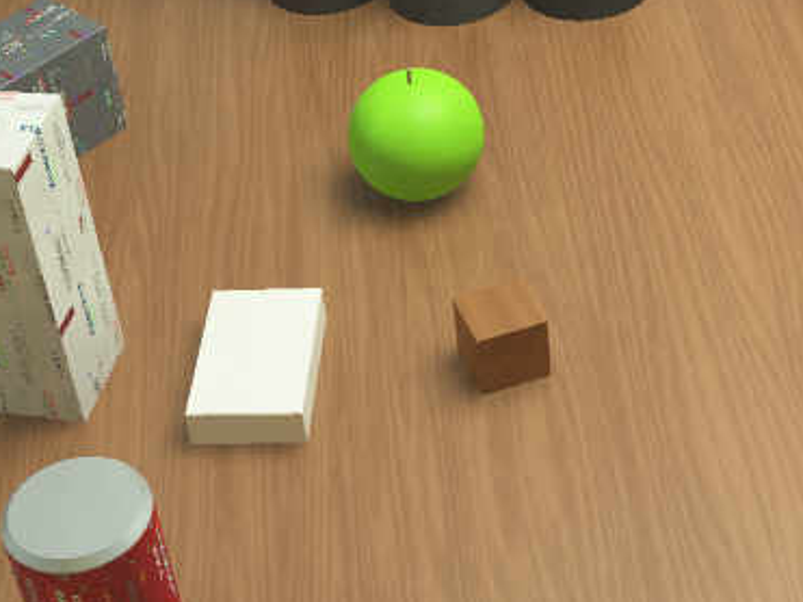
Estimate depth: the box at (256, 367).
Approximately 38.1 inches.
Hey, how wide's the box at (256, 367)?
About 2.6 inches across.
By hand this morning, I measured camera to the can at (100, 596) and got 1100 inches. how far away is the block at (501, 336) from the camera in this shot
Depth: 36.7 inches.
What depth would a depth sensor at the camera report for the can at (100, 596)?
I think there's been a mix-up: it looks like 29.8 inches, not 1100 inches.
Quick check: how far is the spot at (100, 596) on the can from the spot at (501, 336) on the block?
Around 11 inches, point to point.
